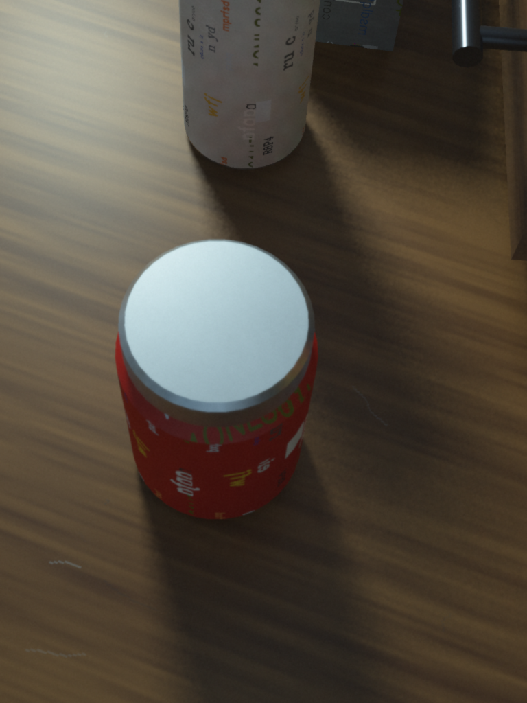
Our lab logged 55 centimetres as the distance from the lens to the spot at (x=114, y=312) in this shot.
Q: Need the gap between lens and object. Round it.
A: 55 centimetres.
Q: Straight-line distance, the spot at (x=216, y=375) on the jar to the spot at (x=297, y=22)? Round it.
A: Approx. 20 centimetres.
